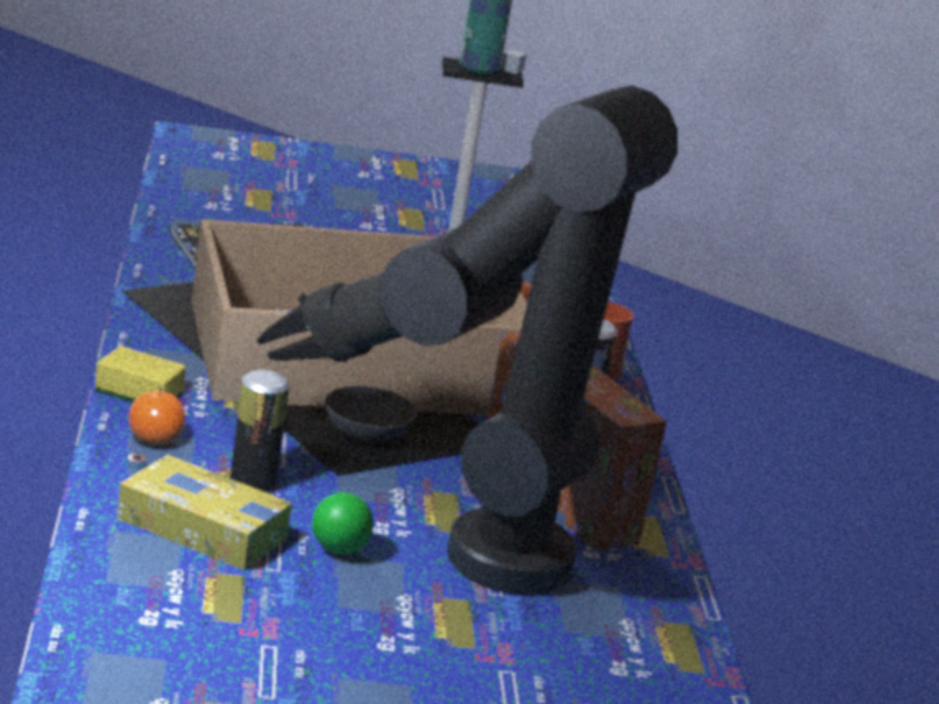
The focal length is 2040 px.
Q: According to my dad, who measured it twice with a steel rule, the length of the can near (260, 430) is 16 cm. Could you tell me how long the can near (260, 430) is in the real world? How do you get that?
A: Real size ≈ 16.0 cm, as given
Answer: 16.0 cm
